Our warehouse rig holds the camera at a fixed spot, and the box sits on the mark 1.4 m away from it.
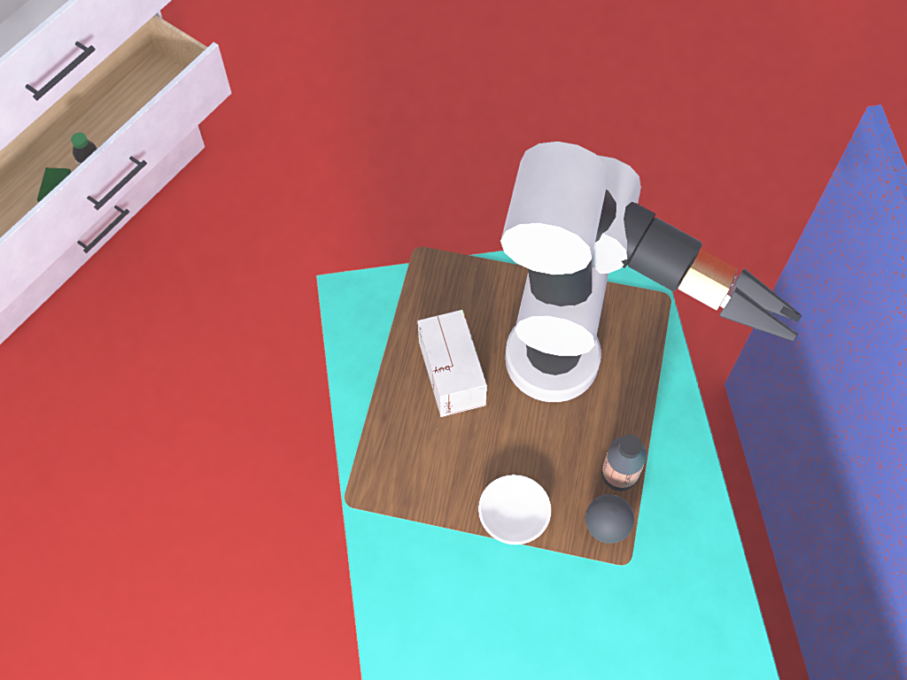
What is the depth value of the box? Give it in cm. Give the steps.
Distance from the camera = 140.0 cm (your figure)
So the depth is 140.0 cm.
